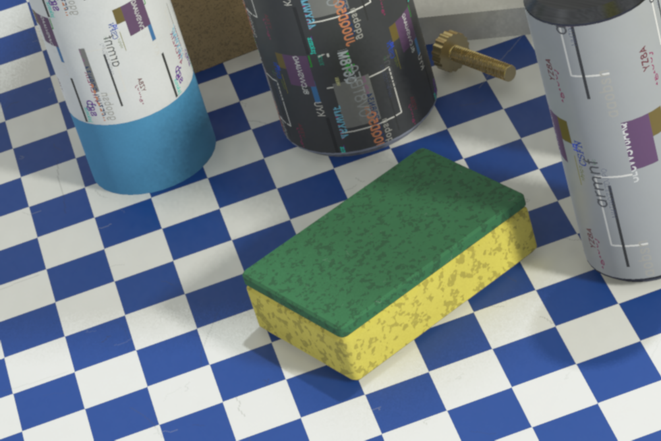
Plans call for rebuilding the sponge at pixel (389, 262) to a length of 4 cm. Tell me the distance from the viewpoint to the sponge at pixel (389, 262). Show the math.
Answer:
Actual size ≈ 11.2 cm
Endpoints: (282, 338), (502, 184)
Apparent size = √((502 - 282)² + (338 - 184)²) = 269 px
Focal length ≈ 2740 px
Distance = focal length · actual size / apparent size = 2740 · 11.2 / 269 = 114.1 cm
